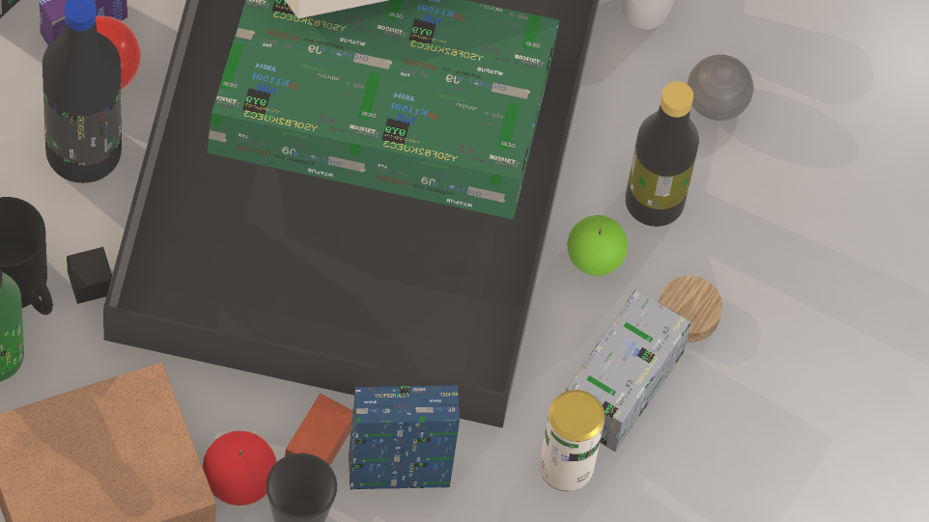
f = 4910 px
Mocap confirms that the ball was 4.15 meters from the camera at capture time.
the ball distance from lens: 4.15 meters
